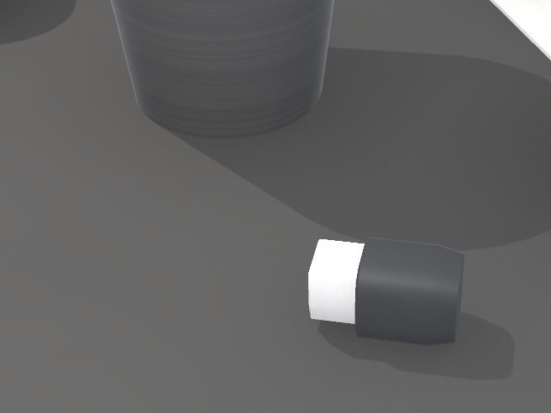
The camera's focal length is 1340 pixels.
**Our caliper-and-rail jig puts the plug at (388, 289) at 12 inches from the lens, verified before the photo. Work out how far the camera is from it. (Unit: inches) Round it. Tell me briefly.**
The depth of the plug at (388, 289) is 12 inches.

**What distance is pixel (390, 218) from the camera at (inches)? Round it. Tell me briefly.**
Pixel (390, 218) sits 14 inches from the camera.

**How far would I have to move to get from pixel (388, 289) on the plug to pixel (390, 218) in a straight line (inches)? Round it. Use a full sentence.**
The Euclidean distance from pixel (388, 289) on the plug to pixel (390, 218) measures 2 inches.

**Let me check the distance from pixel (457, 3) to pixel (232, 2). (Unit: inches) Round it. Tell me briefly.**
The 3D distance between pixel (457, 3) and pixel (232, 2) comes to 5 inches.

